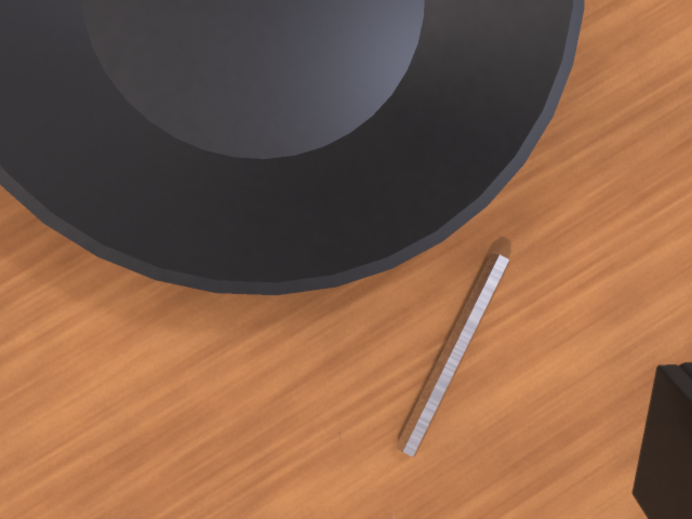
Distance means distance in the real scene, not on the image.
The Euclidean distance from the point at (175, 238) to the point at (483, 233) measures 8.5cm.
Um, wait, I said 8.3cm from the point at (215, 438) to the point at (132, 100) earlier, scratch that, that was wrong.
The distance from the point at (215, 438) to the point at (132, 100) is 9.1cm.
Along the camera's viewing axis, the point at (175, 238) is 16.8cm out.
